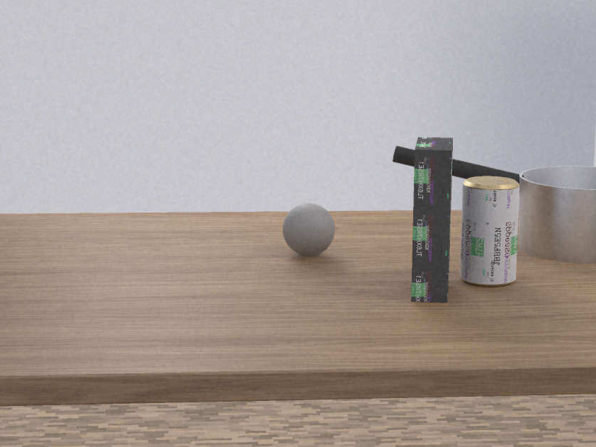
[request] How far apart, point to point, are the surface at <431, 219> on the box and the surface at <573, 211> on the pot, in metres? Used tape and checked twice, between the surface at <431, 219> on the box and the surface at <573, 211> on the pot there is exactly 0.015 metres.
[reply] Roughly 0.27 metres. The 0.015 metres figure must have the wrong number or unit.
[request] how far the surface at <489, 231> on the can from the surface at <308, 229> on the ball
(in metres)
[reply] 0.25 metres
